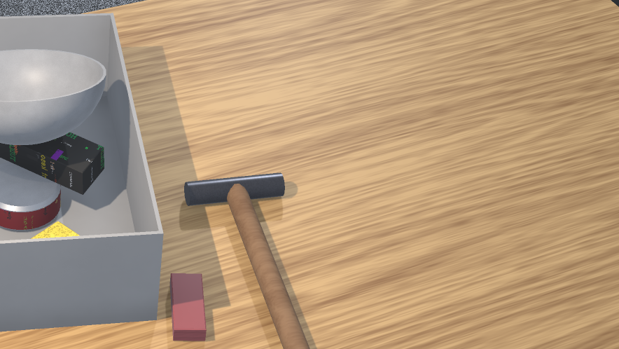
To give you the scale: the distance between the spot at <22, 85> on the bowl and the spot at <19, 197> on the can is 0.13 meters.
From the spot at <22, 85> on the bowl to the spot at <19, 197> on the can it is 0.13 meters.
